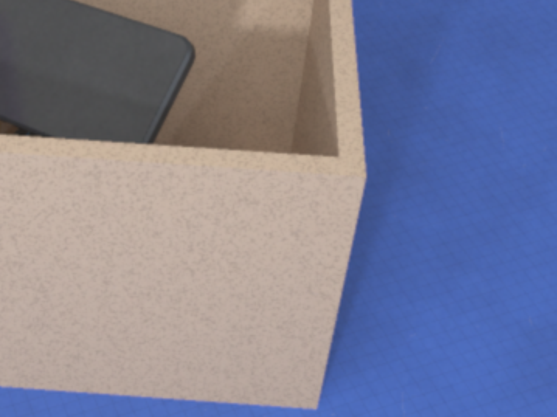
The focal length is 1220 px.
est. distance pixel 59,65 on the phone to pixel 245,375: 18cm.
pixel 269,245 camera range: 55cm.
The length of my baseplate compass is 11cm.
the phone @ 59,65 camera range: 59cm.
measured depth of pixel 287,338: 60cm.
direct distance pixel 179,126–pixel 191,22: 8cm.
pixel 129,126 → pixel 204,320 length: 10cm.
